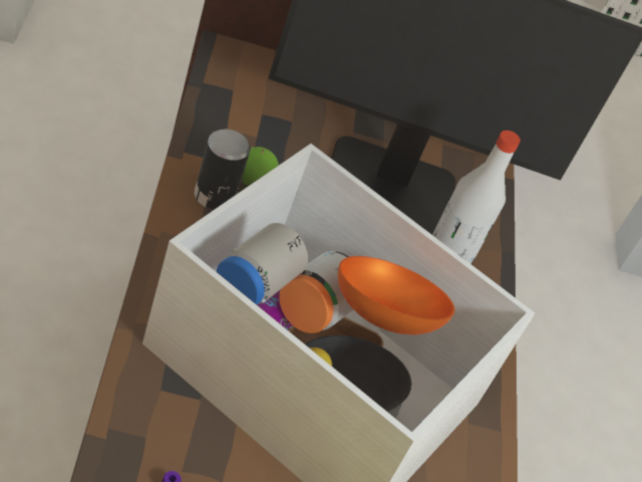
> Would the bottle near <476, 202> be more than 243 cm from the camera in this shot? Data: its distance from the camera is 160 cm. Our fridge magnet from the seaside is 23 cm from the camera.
no
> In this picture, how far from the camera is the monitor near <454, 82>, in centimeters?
167 cm
